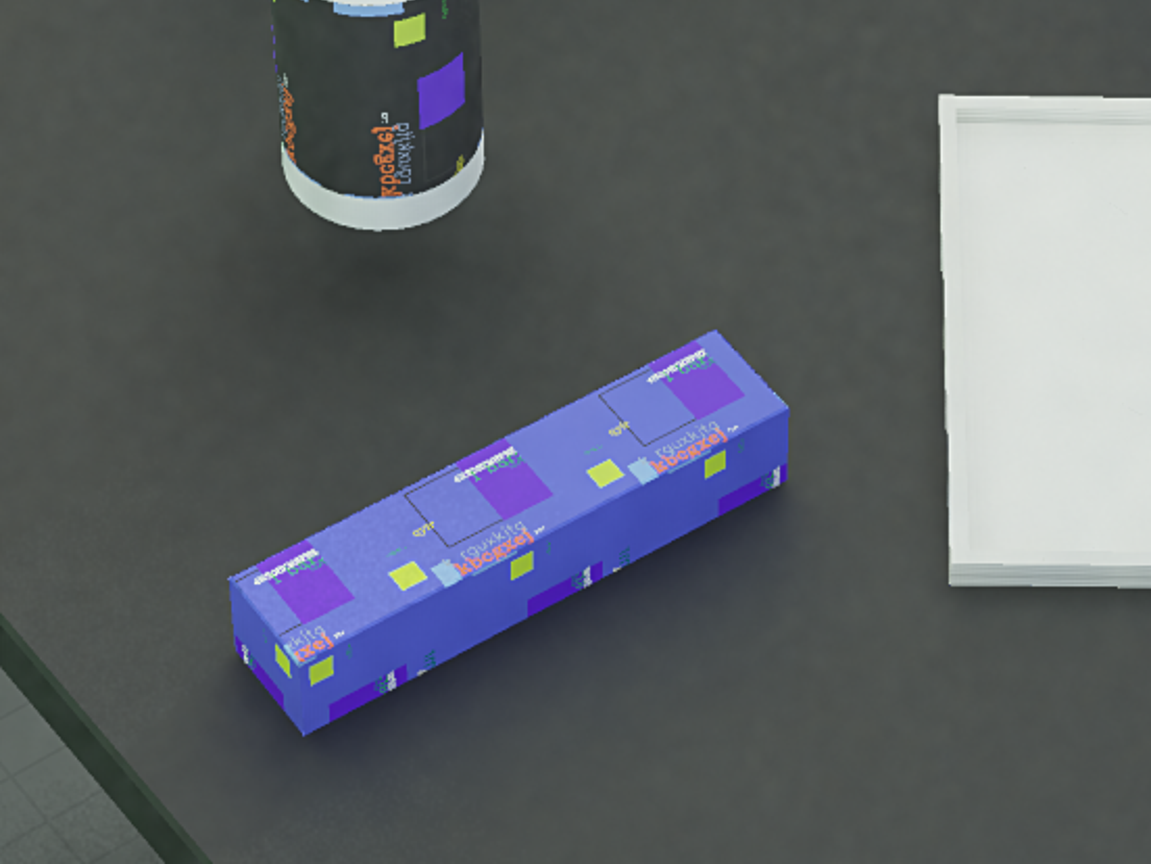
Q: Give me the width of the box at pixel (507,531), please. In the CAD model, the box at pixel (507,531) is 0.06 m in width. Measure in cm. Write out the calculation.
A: Real span = 6.0 cm (as stated)
So the width is 6.0 cm.
